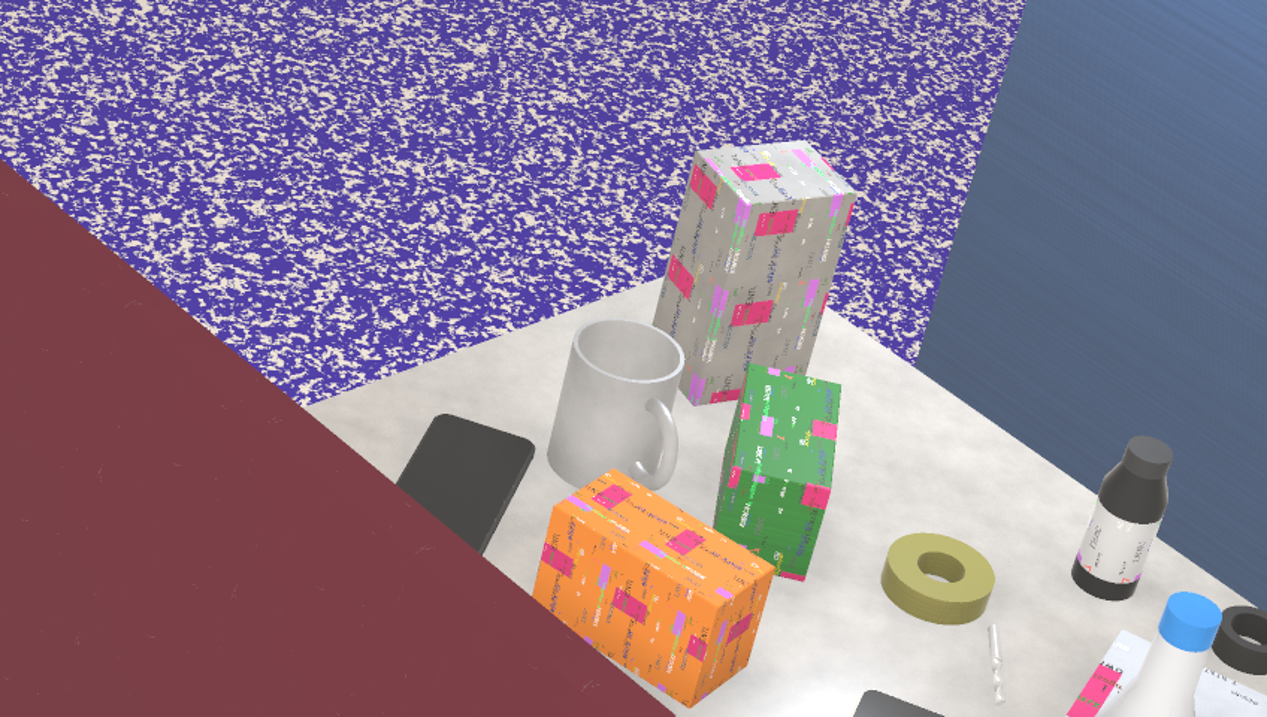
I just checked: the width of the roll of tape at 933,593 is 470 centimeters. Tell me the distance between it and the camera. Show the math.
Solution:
470 centimeters can't be right, so I'll go by the picture.
Actual size ≈ 7.0 cm
Opposite edges: (885, 561), (989, 596)
Size in the image = √((989 − 885)² + (596 − 561)²) = 110 px
Focal length ≈ 3100 px
Depth = focal length × actual size ÷ size in the image = 3100 × 7.0 ÷ 110 = 197.3 cm
